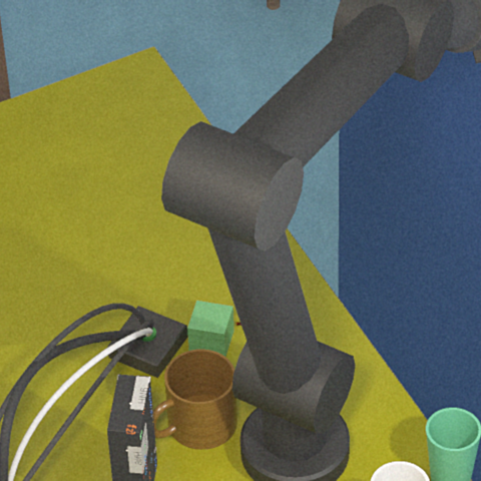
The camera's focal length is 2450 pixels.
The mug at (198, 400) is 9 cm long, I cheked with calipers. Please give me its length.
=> 9 cm
